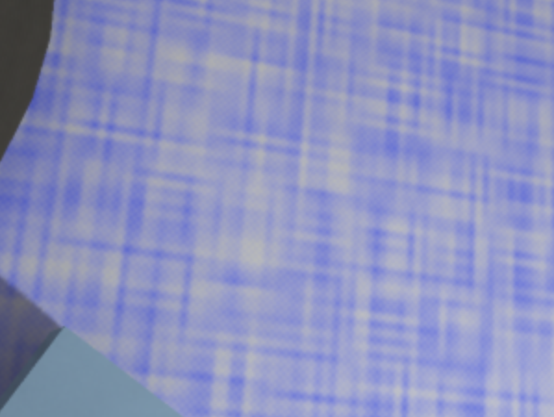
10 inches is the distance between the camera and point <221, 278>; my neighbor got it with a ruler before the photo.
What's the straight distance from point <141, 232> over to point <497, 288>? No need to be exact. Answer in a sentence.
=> The segment joining point <141, 232> and point <497, 288> has a length of 5 inches.
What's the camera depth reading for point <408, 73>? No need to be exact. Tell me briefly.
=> The depth at point <408, 73> is 11 inches.
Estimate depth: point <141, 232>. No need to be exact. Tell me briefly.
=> The range from the camera to point <141, 232> is 10 inches.
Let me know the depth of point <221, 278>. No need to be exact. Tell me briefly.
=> The distance from the camera to point <221, 278> is 10 inches.
